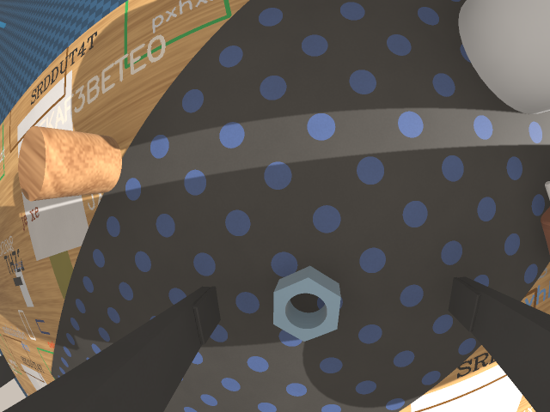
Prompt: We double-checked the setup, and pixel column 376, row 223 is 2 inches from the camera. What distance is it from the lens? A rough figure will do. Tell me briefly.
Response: Measured from the camera, pixel column 376, row 223 is 2 inches away.

